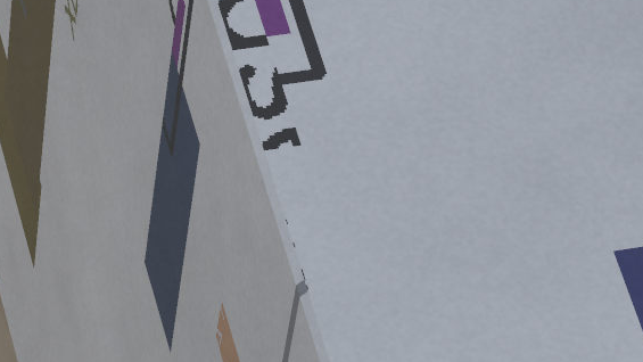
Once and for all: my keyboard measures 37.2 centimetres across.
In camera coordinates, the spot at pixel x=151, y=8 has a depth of 47 centimetres.
